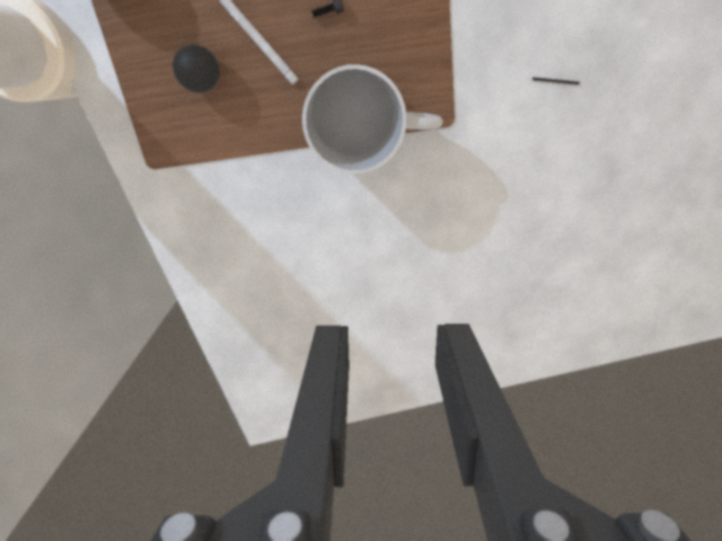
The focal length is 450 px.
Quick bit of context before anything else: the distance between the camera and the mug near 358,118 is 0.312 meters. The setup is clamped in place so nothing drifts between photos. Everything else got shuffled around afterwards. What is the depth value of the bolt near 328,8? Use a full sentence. The camera is separated from the bolt near 328,8 by 0.281 meters.
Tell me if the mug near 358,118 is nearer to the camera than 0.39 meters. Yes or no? yes
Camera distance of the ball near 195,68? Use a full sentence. The z-distance from the camera to the ball near 195,68 is 0.272 meters.
